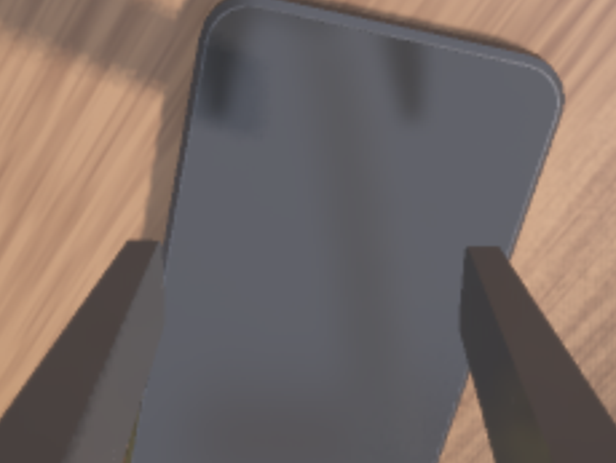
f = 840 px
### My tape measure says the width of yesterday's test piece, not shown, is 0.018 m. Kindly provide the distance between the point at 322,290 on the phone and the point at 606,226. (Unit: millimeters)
65

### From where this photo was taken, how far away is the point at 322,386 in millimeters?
200

